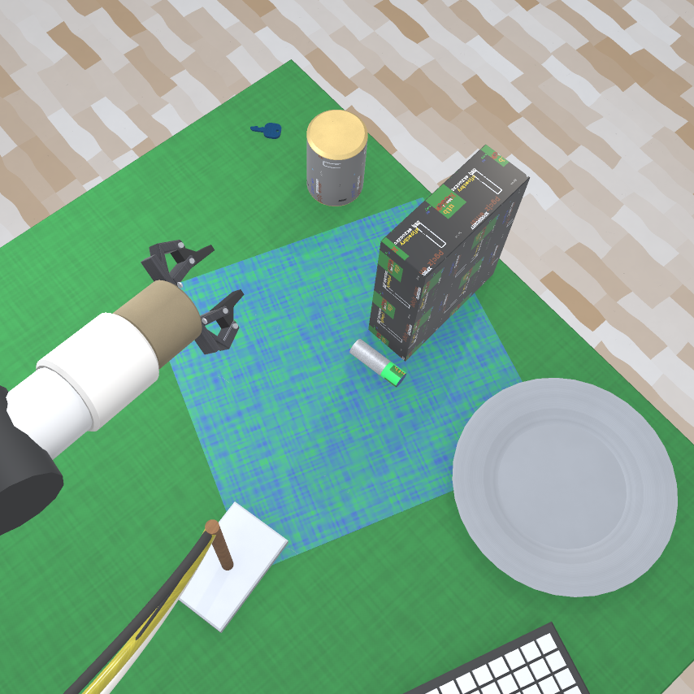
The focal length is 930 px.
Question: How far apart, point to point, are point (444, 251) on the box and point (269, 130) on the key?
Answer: about 417 mm

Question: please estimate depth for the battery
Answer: about 1091 mm

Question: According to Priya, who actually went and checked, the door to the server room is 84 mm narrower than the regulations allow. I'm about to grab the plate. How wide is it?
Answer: about 252 mm

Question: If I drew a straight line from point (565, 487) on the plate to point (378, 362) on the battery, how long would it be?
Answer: about 255 mm

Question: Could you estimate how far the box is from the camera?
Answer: about 932 mm

